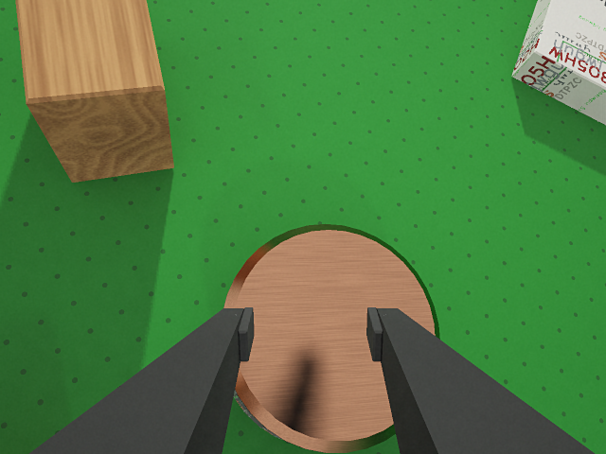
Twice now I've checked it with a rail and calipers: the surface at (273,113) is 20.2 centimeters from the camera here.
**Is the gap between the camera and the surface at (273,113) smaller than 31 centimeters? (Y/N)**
Y

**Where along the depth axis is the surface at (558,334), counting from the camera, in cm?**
19.2 centimeters

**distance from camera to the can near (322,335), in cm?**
14.4 centimeters

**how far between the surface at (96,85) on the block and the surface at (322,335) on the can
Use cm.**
9.7 centimeters

